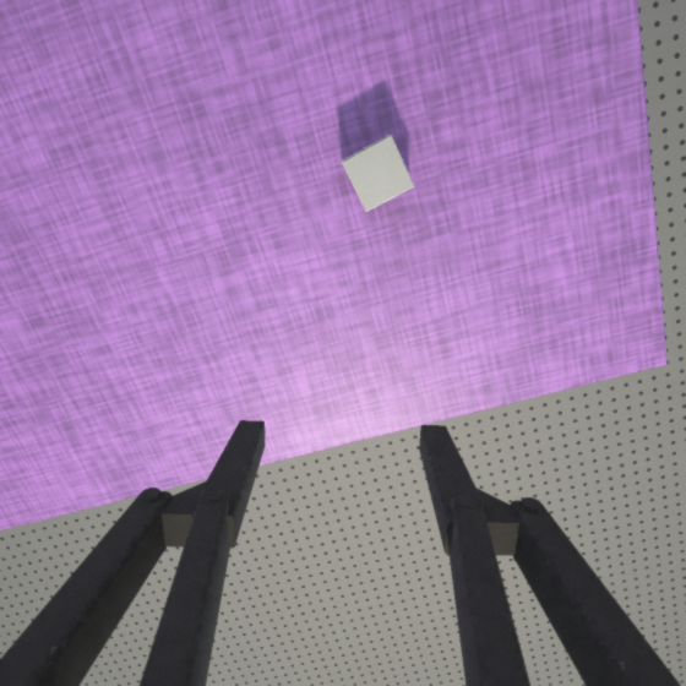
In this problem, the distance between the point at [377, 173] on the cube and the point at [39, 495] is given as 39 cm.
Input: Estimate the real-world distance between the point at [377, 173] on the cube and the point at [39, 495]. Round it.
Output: The straight-line distance between the point at [377, 173] on the cube and the point at [39, 495] is 39 cm.
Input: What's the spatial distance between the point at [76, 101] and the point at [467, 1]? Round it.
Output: The segment joining the point at [76, 101] and the point at [467, 1] has a length of 25 cm.
